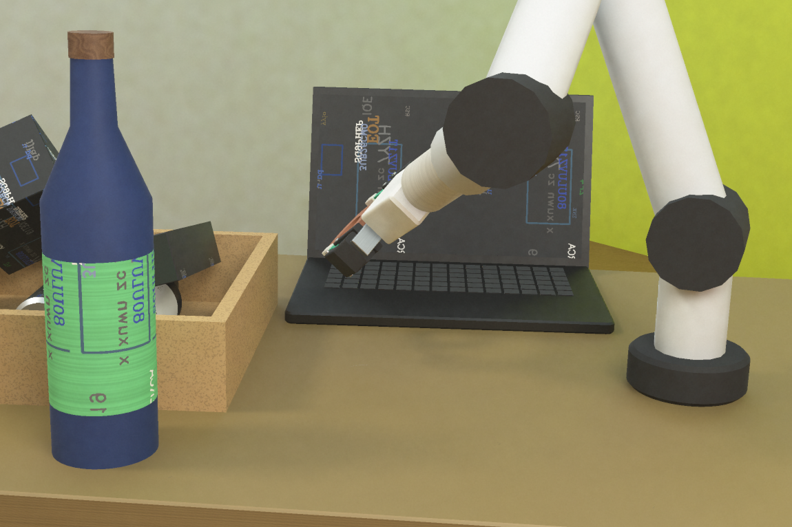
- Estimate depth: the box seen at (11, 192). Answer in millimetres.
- Around 1033 mm
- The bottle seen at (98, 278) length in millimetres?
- Around 303 mm
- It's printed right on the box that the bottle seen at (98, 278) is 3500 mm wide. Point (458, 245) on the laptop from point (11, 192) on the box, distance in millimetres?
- Around 526 mm
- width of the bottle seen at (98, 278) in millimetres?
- It looks closer to 74 mm, so I'd double-check that 3500 mm.
